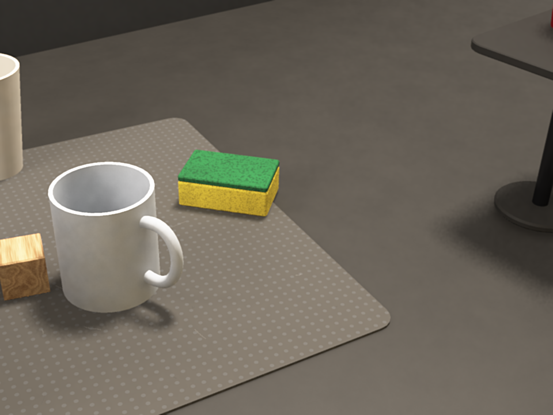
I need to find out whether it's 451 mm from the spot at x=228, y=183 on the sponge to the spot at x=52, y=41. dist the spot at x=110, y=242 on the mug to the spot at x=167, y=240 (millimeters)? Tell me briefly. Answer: 45 mm
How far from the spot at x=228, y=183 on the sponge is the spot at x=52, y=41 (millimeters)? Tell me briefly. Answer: 588 mm or so.
